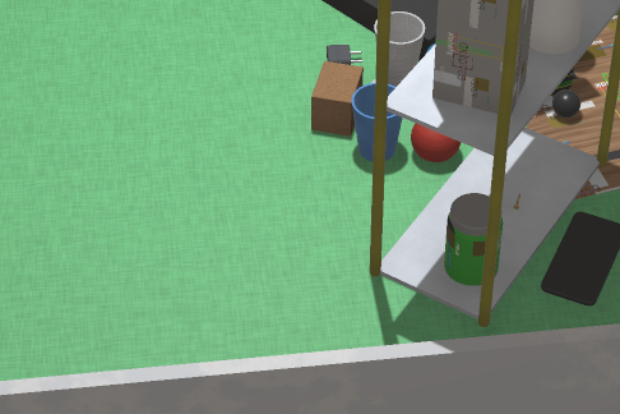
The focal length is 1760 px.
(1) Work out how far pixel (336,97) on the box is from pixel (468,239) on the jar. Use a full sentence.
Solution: A string stretched from pixel (336,97) on the box to pixel (468,239) on the jar would measure 0.34 m.
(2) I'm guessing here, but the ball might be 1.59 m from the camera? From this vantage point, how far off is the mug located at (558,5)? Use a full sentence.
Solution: The z-distance from the camera to the mug located at (558,5) is 2.08 m.
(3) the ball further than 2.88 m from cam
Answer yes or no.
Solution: no
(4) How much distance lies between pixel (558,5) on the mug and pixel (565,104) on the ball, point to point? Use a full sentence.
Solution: Pixel (558,5) on the mug and pixel (565,104) on the ball are 0.39 m apart.
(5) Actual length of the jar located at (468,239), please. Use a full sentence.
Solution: The span of the jar located at (468,239) along its longest direction is 0.12 m.
